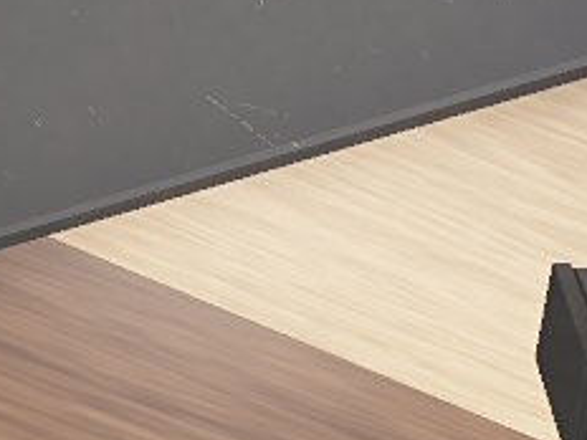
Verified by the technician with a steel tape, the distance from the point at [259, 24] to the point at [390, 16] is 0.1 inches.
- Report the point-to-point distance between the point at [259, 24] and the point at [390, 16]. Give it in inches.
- I think there's been a mix-up: it looks like 1.4 inches, not 0.1 inches.
